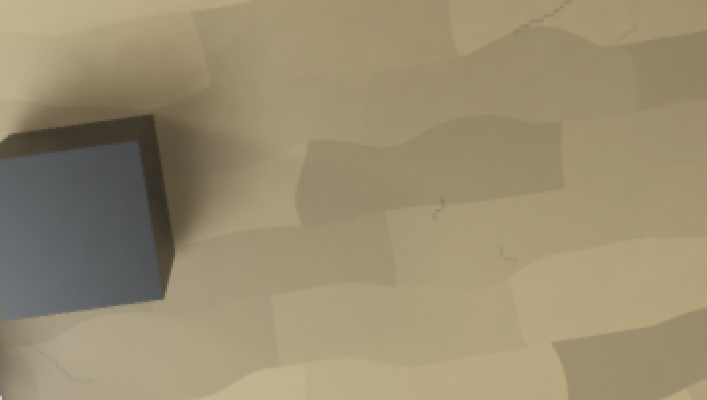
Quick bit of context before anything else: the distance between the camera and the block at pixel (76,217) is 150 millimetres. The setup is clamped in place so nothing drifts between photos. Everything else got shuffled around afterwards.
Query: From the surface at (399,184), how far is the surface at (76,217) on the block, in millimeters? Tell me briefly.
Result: It comes to 51 millimetres.
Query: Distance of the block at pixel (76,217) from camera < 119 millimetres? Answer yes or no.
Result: no
